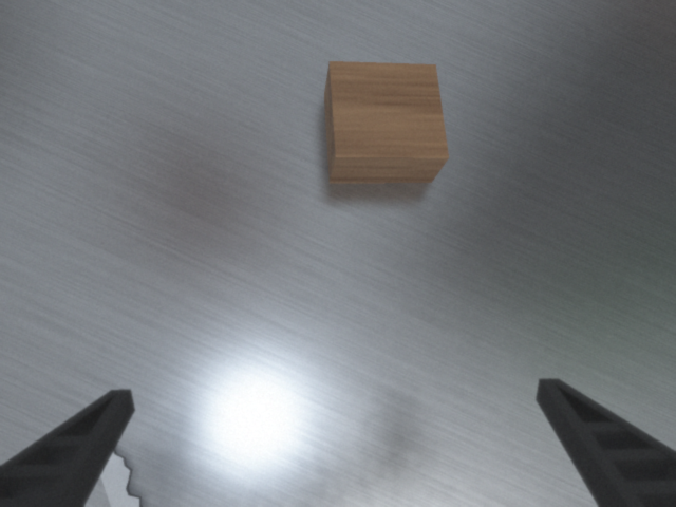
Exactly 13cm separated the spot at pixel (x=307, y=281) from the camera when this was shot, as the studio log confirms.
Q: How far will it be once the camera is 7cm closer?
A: 6cm
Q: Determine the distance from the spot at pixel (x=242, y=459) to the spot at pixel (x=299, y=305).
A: 4cm
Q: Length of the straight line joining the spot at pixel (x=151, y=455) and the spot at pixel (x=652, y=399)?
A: 13.1cm
